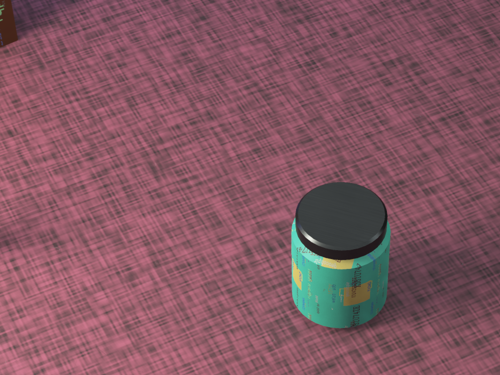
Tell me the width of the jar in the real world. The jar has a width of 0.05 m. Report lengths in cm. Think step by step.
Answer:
Actual size = 5.0 cm (your figure)
No estimate is needed, so the answer is 5.0 cm.
